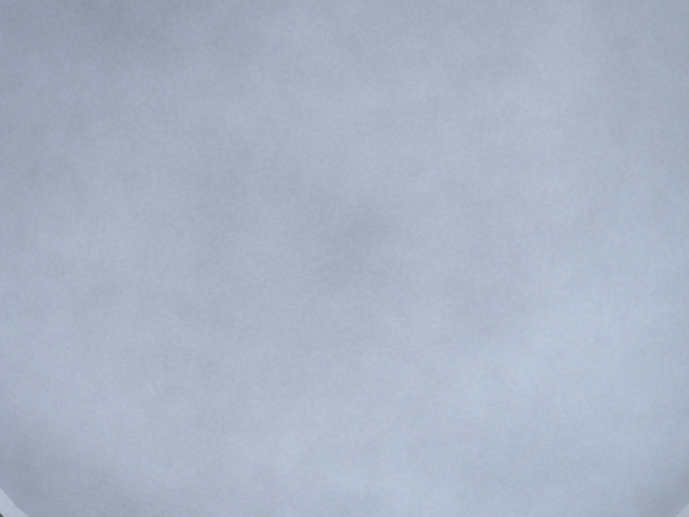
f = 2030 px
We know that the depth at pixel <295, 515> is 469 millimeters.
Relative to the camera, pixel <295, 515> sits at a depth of 469 millimeters.
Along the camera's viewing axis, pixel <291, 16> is 514 millimeters out.
